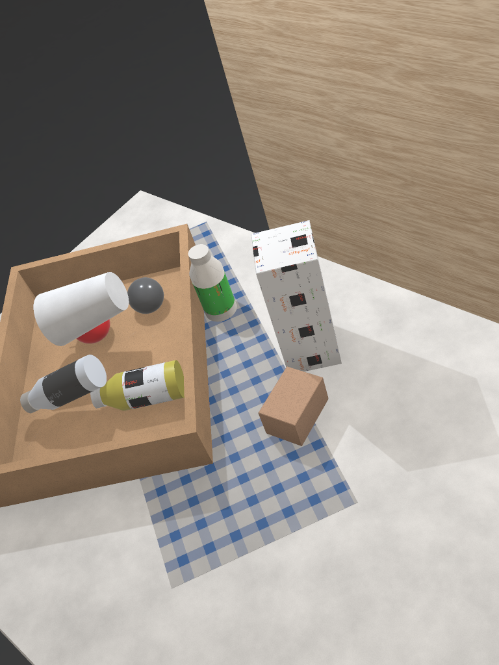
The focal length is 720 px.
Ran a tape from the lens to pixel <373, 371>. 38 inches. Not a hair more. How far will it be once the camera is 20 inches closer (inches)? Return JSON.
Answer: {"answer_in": 18}
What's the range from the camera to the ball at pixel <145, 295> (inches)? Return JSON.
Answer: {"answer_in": 43.1}
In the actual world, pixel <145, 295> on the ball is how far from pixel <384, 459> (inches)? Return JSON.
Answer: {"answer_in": 17.4}
